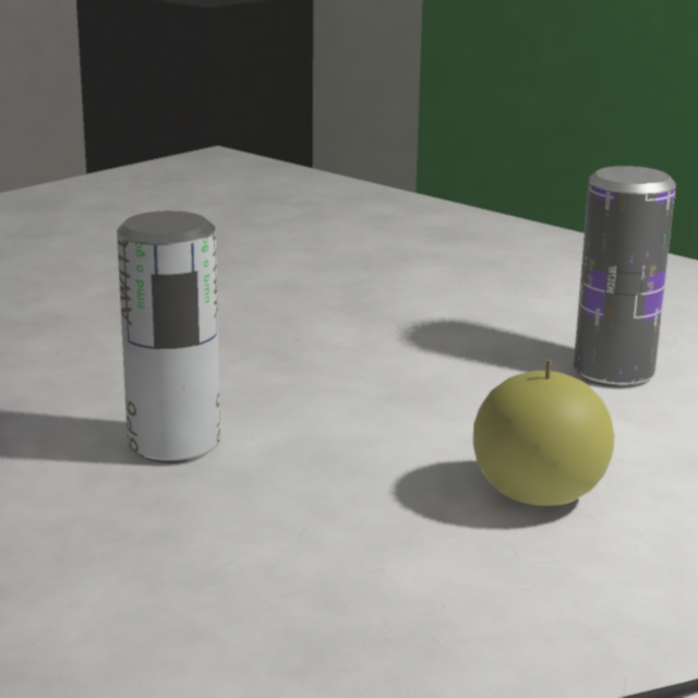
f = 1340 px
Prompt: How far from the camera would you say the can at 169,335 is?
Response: 71.9 cm

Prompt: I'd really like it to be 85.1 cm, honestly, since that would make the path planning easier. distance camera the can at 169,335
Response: 71.9 cm

